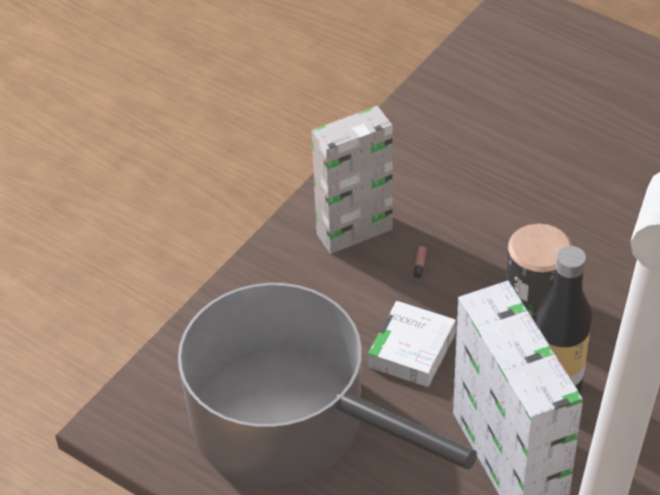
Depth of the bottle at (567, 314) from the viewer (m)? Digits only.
1.81
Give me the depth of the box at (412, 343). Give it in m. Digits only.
1.97
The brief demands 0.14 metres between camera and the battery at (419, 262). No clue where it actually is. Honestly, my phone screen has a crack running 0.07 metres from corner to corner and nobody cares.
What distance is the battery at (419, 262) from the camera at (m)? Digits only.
2.07
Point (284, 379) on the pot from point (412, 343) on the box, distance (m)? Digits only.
0.15
